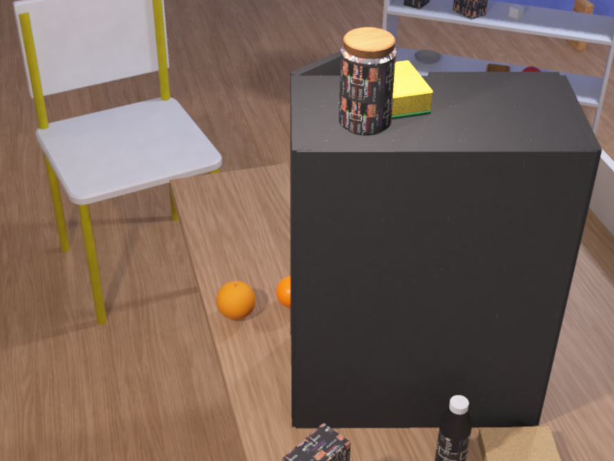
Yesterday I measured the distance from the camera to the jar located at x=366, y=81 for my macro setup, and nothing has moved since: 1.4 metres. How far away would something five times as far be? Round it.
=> 7 metres.
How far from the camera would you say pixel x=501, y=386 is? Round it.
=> 1.7 metres.
